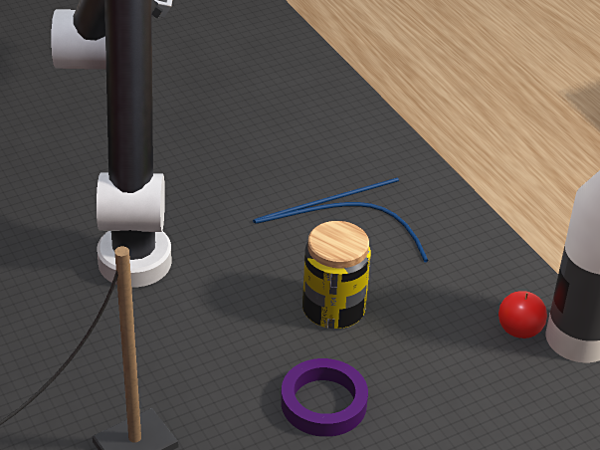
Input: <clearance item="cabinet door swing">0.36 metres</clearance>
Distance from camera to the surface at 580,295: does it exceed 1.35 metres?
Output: yes
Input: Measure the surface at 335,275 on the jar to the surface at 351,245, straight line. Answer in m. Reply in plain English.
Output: About 0.04 metres.
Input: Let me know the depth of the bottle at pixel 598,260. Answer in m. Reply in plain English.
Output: Close to 1.62 metres.
